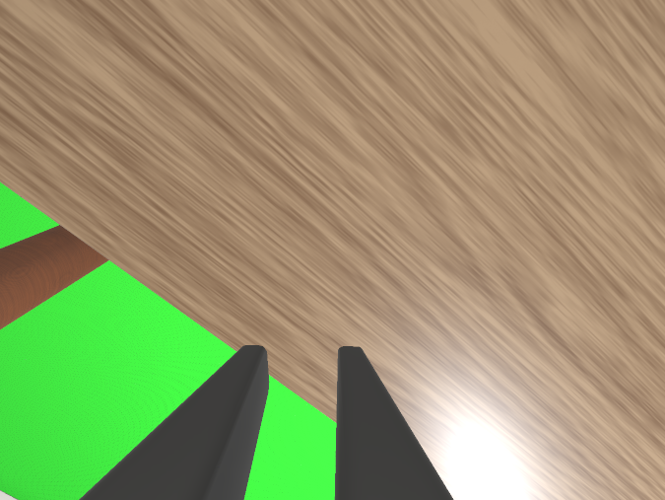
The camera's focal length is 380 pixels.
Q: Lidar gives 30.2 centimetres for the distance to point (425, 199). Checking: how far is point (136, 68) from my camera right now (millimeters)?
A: Depth: 274 mm.
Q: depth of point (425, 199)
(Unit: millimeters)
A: It's 302 mm.
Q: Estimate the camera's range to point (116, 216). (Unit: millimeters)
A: 311 mm.
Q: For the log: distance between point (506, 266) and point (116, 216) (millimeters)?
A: It comes to 325 mm.
